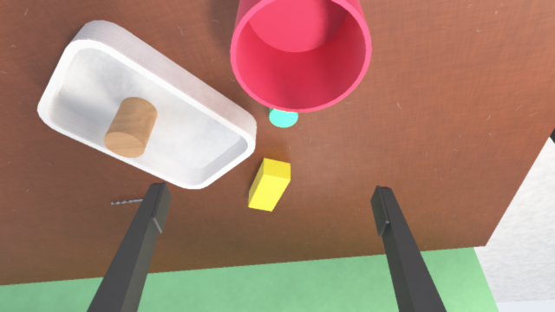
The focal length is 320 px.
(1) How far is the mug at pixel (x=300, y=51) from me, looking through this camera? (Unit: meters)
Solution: approx. 0.267 metres
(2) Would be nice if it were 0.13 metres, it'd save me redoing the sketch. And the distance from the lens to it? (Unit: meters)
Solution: approx. 0.267 metres
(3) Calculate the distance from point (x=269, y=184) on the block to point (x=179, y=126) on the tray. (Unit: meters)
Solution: approx. 0.121 metres
